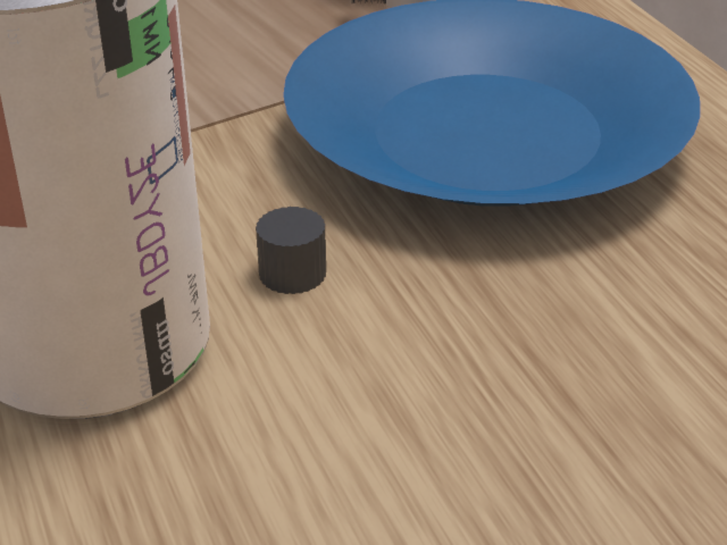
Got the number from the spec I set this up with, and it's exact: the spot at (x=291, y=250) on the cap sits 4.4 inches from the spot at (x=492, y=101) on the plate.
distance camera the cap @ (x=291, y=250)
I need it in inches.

12.6 inches

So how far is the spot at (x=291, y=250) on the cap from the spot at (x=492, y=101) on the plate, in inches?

4.4 inches

